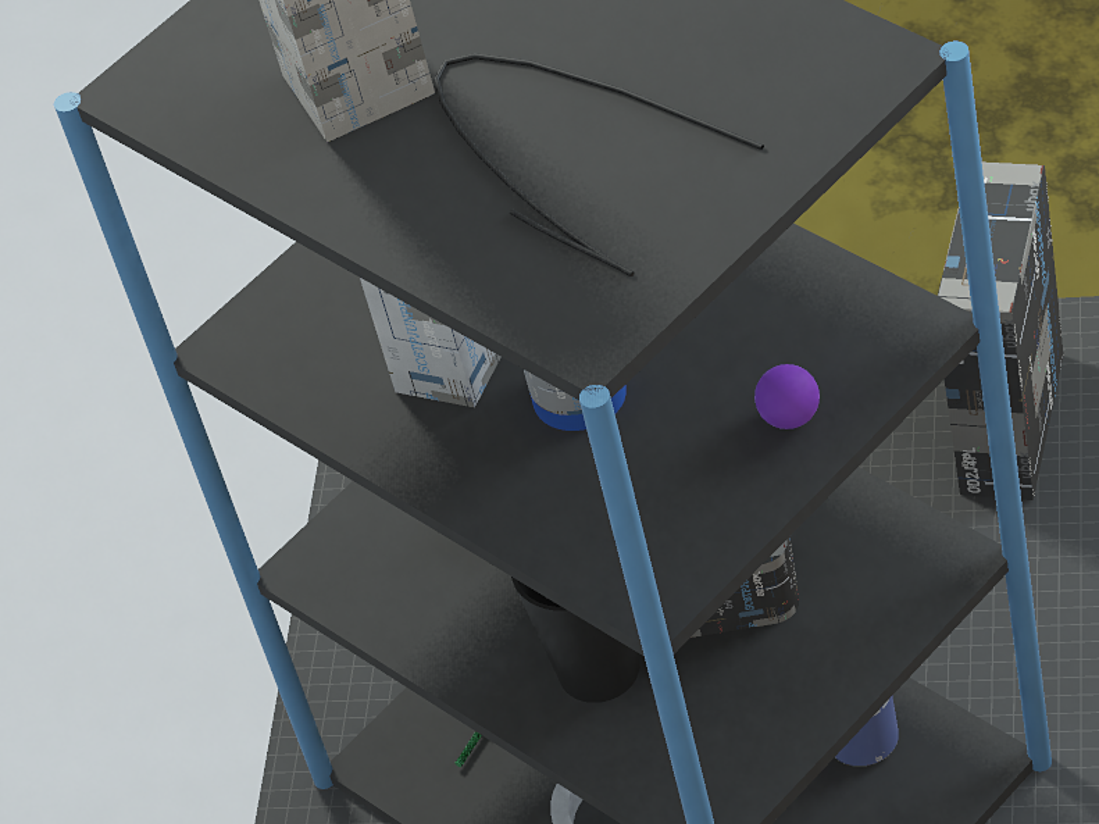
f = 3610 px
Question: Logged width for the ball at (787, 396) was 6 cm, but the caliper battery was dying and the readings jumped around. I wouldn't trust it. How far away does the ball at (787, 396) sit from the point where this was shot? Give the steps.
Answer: Physical size ≈ 3.9 cm
Edge pixels: (755, 396), (819, 396)
Size in pixels = 819 - 755 = 64 px
Depth = focal length * physical size / size in pixels = 3610 * 3.9 / 64 = 220.0 cm
